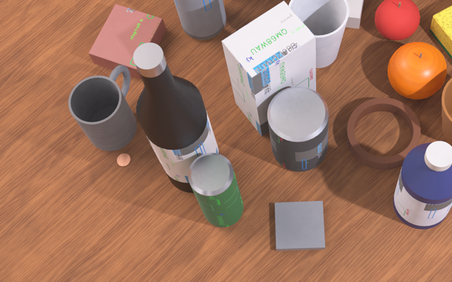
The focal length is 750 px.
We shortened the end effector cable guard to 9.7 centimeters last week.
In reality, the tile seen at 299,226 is 6.1 centimeters wide.
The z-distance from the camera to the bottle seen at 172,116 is 80.5 centimeters.
